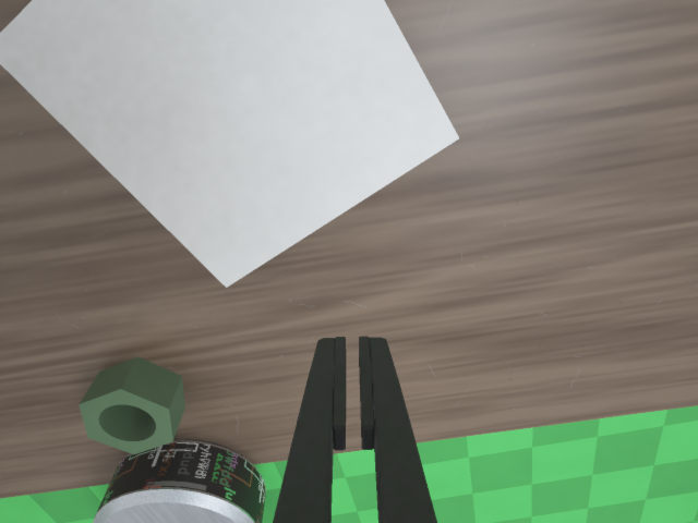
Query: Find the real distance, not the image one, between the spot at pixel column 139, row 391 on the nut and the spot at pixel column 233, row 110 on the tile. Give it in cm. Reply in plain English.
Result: The straight-line distance between the spot at pixel column 139, row 391 on the nut and the spot at pixel column 233, row 110 on the tile is 12.9cm.
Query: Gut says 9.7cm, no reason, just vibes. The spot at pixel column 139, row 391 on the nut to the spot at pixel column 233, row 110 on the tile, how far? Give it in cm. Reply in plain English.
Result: From the spot at pixel column 139, row 391 on the nut to the spot at pixel column 233, row 110 on the tile it is 12.9cm.
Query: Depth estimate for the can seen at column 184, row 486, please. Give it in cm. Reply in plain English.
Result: The can seen at column 184, row 486 sits 21.1cm from the camera.
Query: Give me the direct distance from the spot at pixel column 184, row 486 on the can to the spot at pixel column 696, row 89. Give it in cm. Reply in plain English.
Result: The direct distance between the spot at pixel column 184, row 486 on the can and the spot at pixel column 696, row 89 works out to 26.8cm.
